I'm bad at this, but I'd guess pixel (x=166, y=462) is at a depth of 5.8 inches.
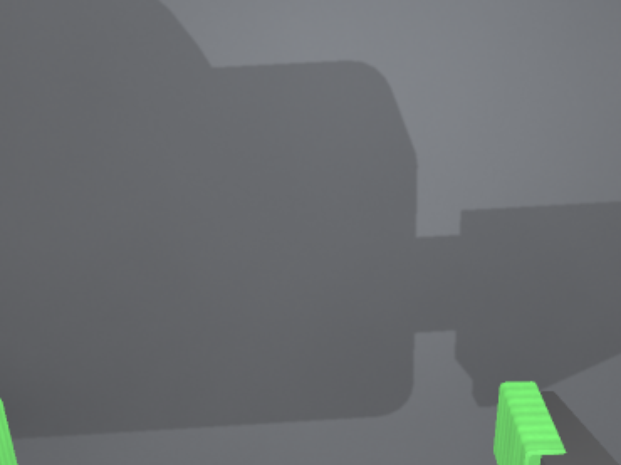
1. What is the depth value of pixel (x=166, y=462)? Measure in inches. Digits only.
6.4
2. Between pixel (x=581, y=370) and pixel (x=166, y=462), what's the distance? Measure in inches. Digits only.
3.4
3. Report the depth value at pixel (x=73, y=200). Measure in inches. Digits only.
5.4
